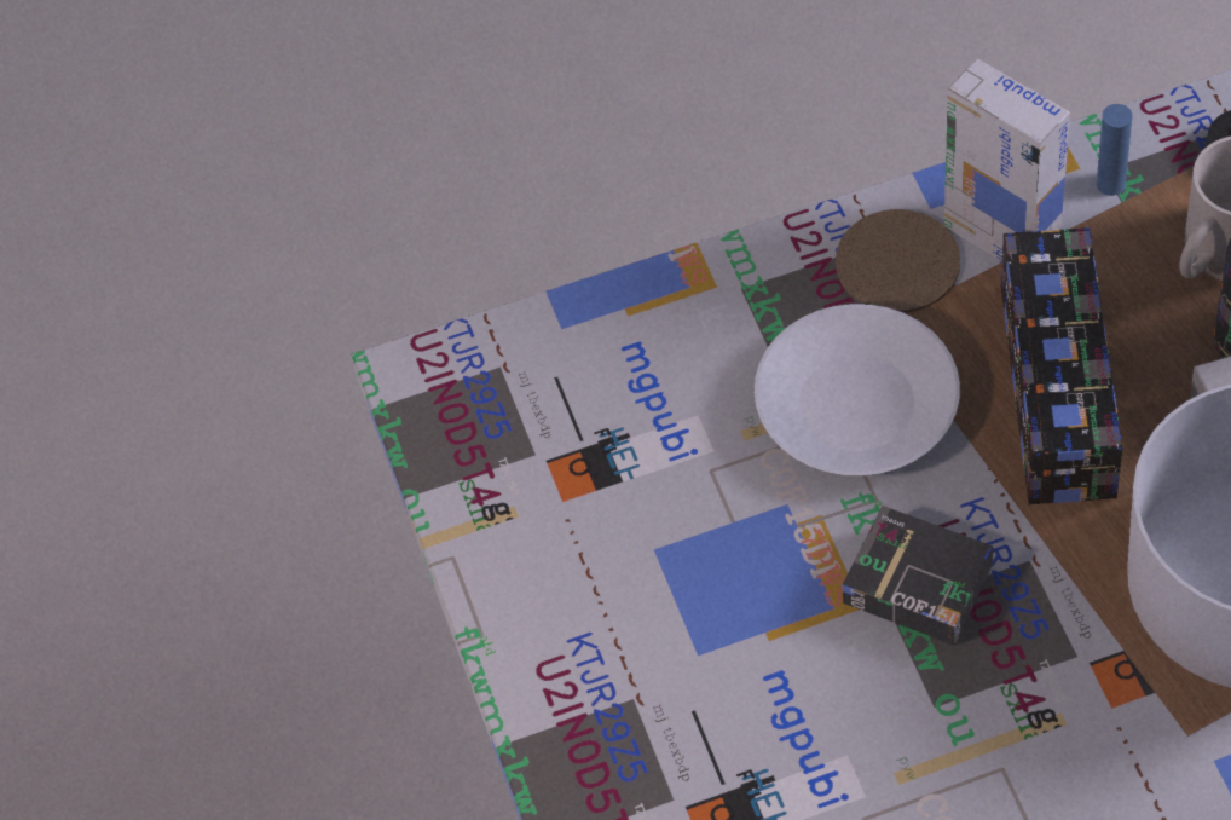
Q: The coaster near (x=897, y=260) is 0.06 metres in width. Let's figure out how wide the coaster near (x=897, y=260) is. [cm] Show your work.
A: Physical size = 6.0 cm (from the question)
There's nothing to calculate: the width is 6.0 cm.
